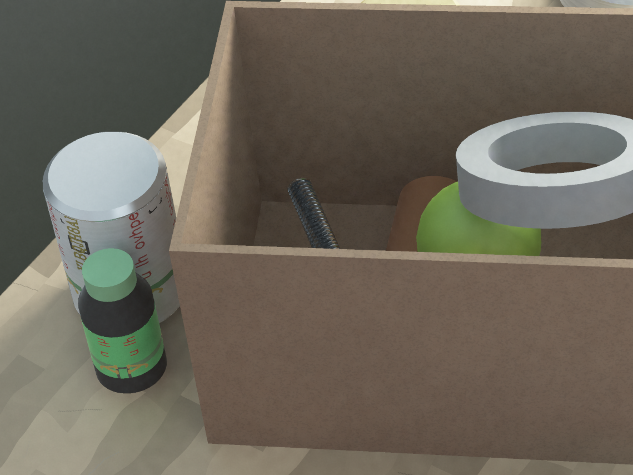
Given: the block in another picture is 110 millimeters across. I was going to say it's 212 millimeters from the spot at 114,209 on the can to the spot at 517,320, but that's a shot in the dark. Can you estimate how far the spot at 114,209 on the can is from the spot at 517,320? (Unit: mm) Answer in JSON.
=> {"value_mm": 252}
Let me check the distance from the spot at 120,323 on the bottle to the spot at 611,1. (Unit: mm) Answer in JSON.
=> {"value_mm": 435}
